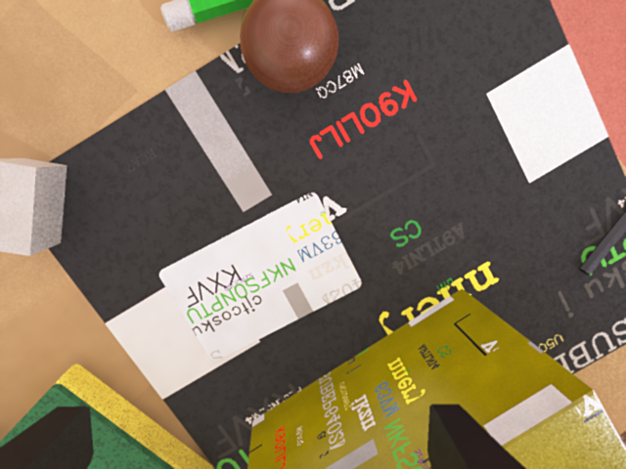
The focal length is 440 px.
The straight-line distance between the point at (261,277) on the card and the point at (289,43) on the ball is 108 mm.
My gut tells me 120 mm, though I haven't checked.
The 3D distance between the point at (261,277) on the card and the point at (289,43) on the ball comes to 108 mm.
